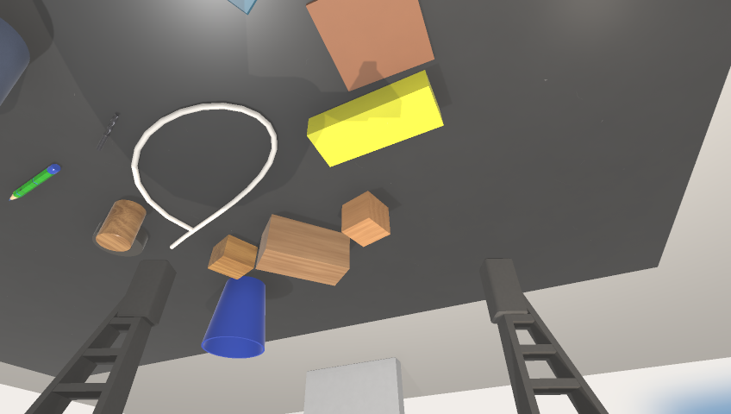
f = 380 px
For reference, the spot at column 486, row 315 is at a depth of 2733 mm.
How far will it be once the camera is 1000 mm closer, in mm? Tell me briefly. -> It works out to 1733 mm.
